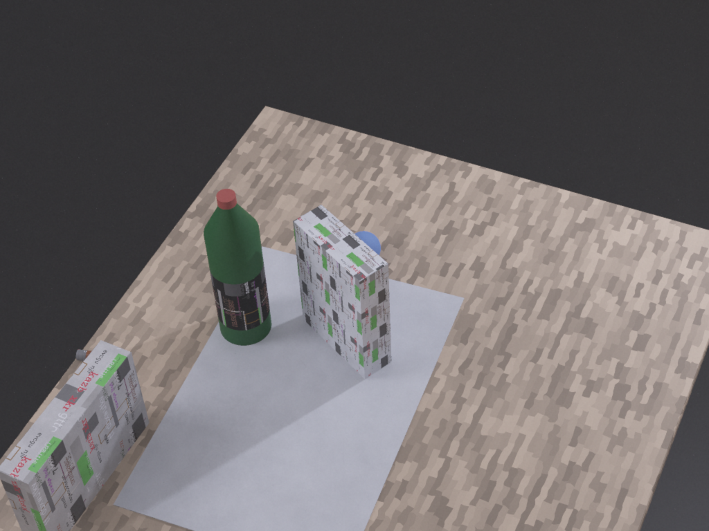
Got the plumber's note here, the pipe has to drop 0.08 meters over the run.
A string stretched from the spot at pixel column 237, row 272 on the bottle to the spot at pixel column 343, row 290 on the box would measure 0.17 meters.
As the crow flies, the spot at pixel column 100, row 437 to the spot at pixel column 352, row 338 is 0.43 meters.
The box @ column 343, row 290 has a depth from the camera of 2.13 meters.
